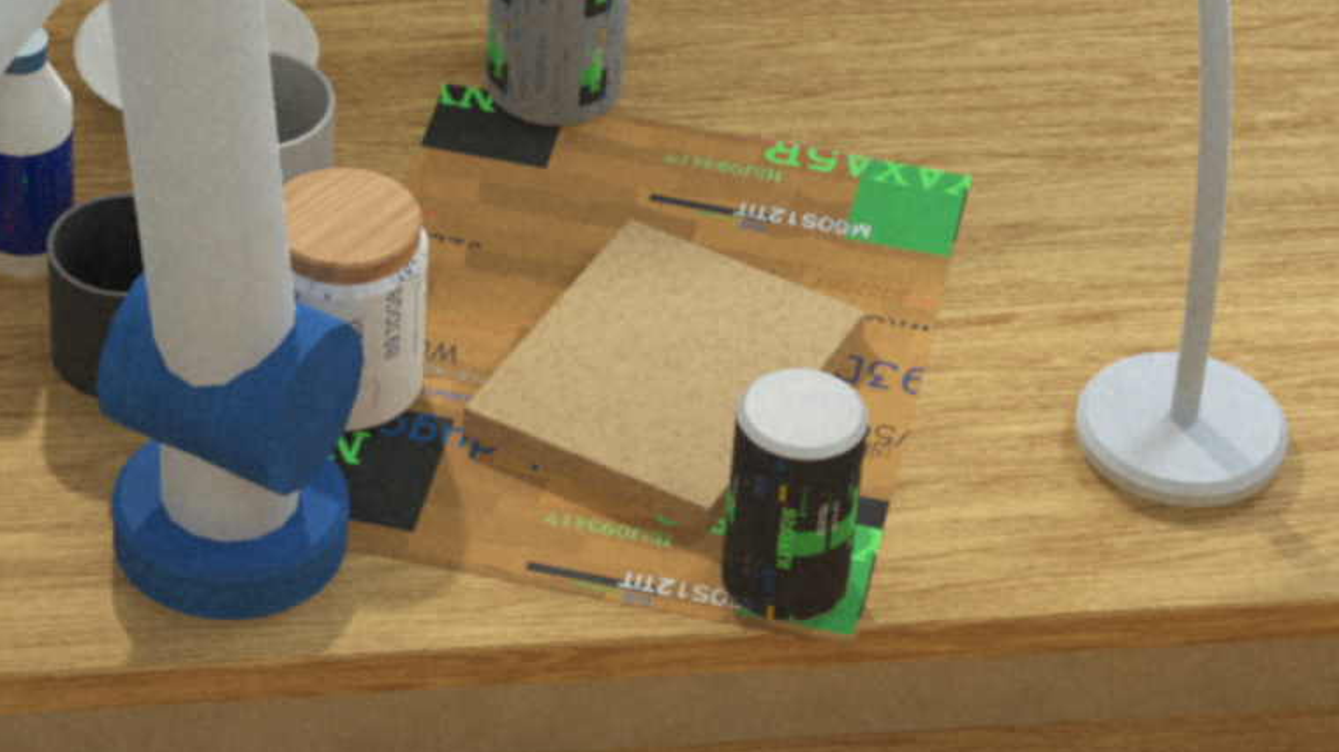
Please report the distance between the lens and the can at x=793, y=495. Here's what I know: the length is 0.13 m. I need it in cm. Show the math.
Physical size ≈ 13.0 cm (from the question)
Endpoints: (777, 621), (807, 371)
Size in pixels = √((807 − 777)² + (621 − 371)²) = 252 px
Focal length ≈ 4670 px
Depth = focal length × physical size ÷ size in pixels = 4670 × 13.0 ÷ 252 = 240.9 cm
